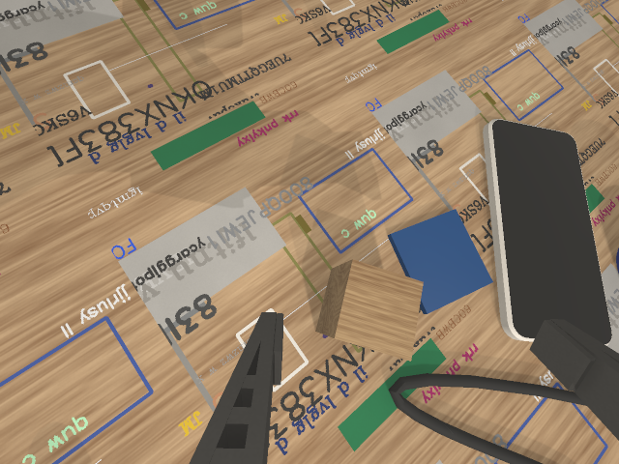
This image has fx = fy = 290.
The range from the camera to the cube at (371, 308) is 0.132 meters.
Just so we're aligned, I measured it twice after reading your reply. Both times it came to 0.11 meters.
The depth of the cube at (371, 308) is 0.11 meters.
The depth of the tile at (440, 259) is 0.152 meters.
